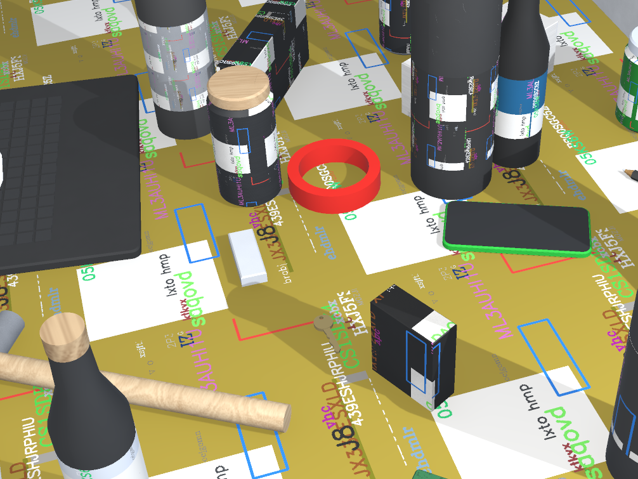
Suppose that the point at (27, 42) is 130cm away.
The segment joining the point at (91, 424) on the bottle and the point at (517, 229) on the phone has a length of 46.5cm.
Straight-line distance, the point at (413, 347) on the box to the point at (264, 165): 27.3cm.
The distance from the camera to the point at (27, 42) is 130cm.
